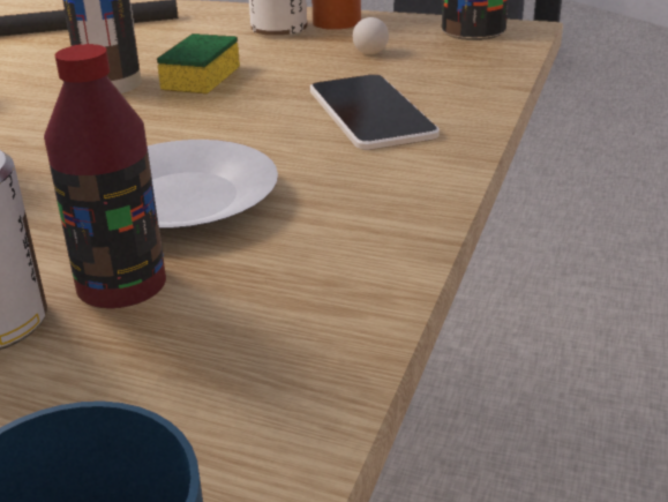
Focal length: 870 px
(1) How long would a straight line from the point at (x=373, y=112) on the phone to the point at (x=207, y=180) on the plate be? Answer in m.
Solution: 0.187
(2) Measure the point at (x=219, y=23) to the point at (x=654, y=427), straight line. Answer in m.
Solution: 1.1
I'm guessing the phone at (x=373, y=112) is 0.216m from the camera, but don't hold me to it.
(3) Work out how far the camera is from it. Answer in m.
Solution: 0.808
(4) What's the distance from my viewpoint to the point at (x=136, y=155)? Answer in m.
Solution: 0.521
